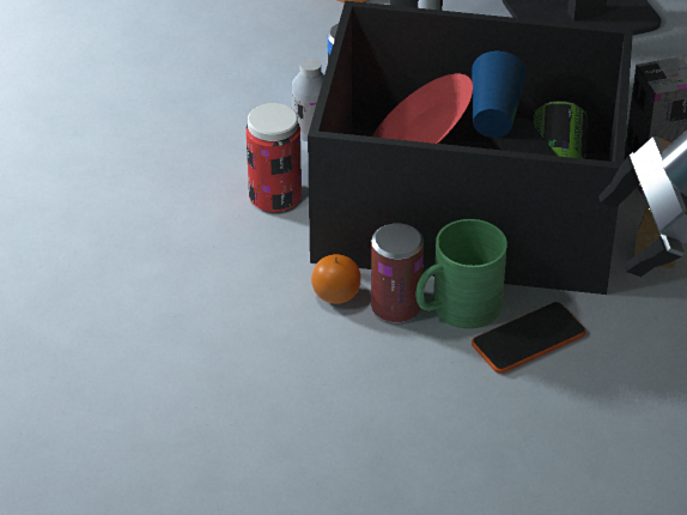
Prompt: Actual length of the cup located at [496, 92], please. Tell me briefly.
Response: 0.4 ft.

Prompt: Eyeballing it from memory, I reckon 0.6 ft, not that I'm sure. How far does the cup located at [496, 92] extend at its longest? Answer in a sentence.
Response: It comes to about 0.4 ft.

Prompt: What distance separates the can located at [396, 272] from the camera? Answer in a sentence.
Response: I'd estimate 7.5 ft.

